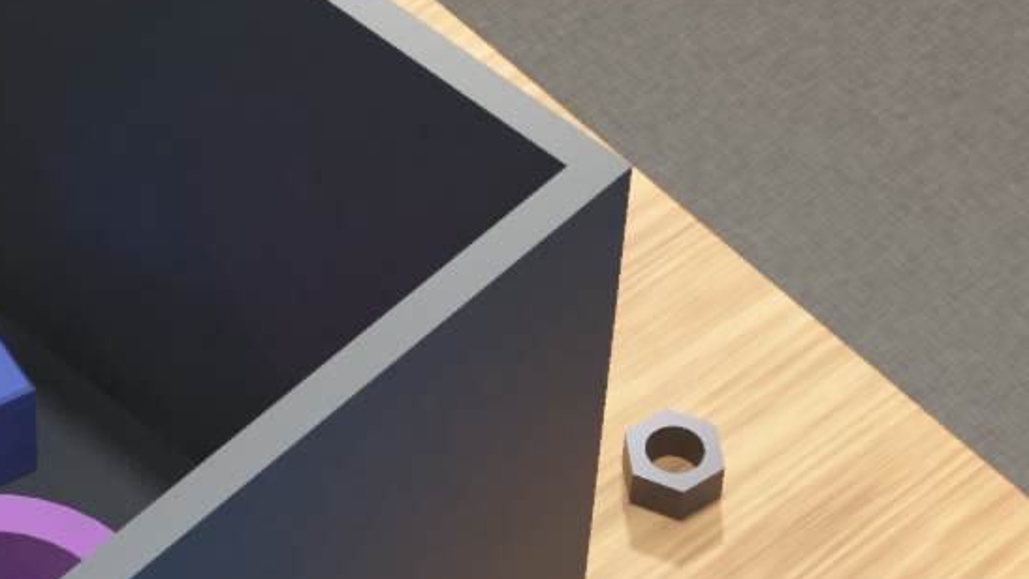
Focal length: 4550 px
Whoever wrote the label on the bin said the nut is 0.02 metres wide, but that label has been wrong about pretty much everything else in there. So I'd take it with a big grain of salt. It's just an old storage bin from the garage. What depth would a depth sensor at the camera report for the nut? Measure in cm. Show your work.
Actual span ≈ 2.7 cm
Opposite edges: (625, 472), (721, 455)
Span in the image = √((721 − 625)² + (472 − 455)²) = 97 px
Distance = focal length × actual span / span in the image = 4550 × 2.7 / 97 = 126.6 cm
